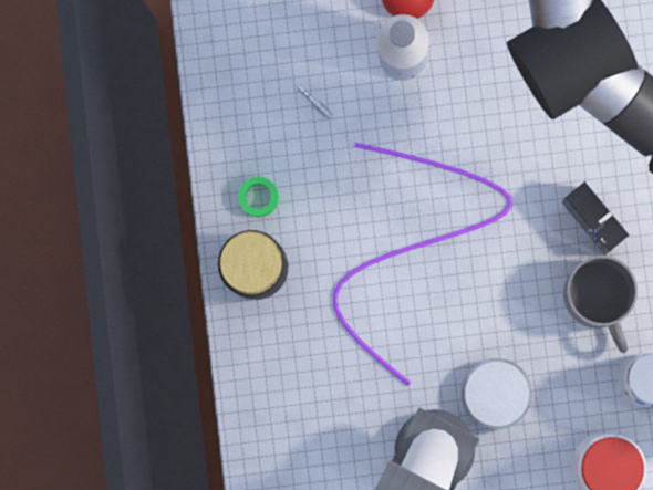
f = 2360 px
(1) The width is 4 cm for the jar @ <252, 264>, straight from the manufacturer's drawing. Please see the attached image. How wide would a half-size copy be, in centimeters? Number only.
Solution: 2
